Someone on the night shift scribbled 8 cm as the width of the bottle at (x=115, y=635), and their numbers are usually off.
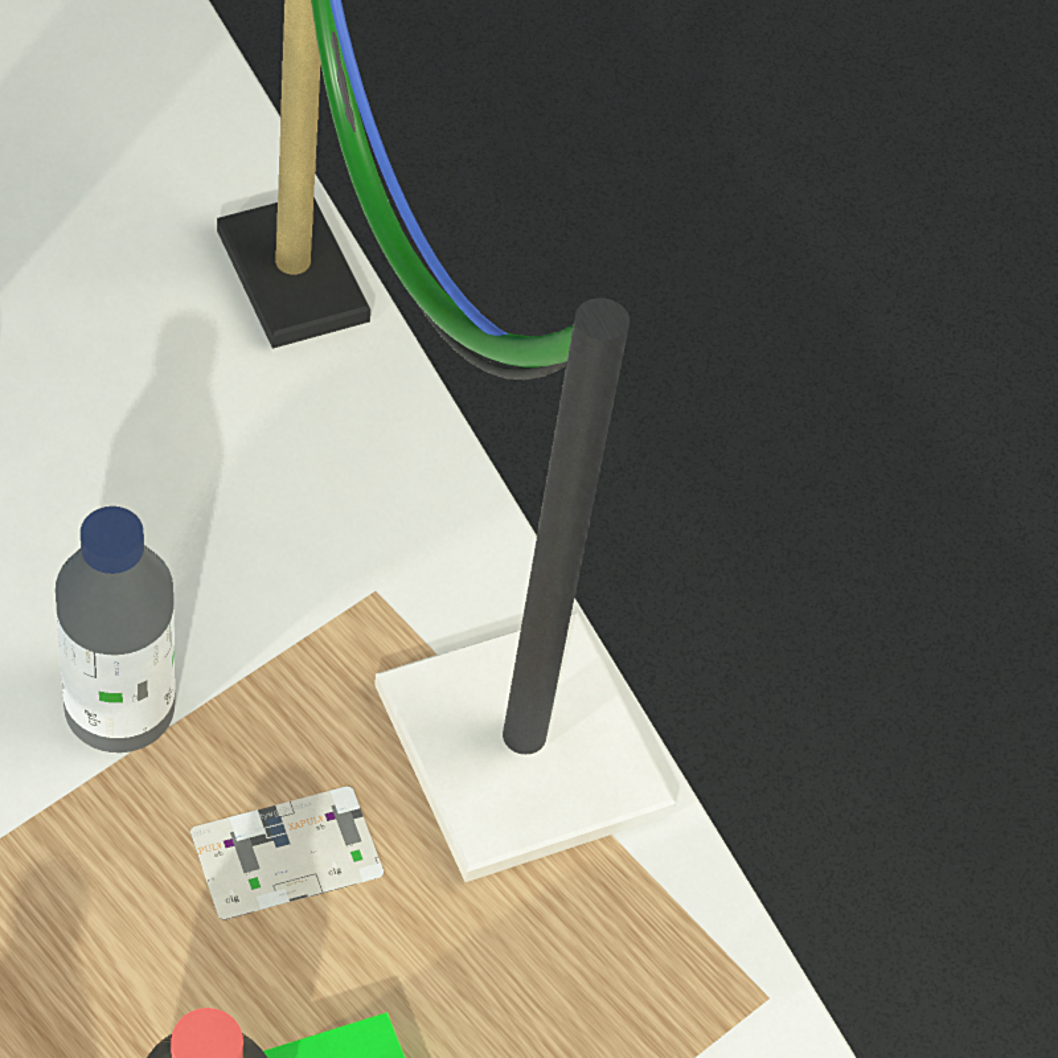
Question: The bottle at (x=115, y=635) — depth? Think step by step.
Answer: Actual span ~ 5.6 cm
Edges: (58, 629), (173, 629)
Span in the image = 173 - 58 = 115 px
Focal length ~ 2780 px
Depth = focal length * actual span / span in the image = 2780 * 5.6 / 115 = 135.4 cm
